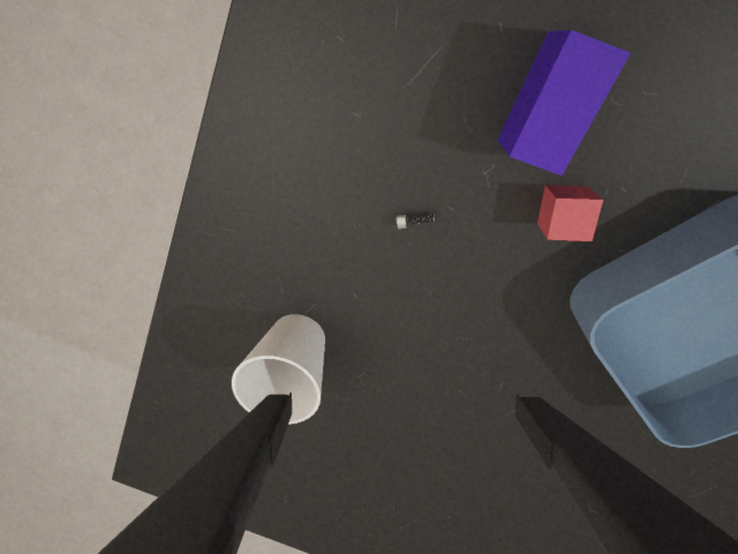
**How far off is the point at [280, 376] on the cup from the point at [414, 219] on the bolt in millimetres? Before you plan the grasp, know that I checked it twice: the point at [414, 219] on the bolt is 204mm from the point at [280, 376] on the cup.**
204

